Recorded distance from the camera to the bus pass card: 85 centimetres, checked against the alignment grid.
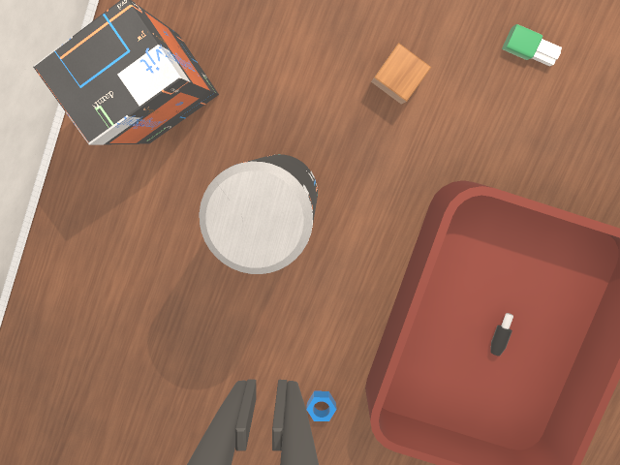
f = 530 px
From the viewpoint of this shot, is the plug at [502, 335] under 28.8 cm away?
No
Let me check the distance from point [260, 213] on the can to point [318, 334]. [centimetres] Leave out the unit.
17.4
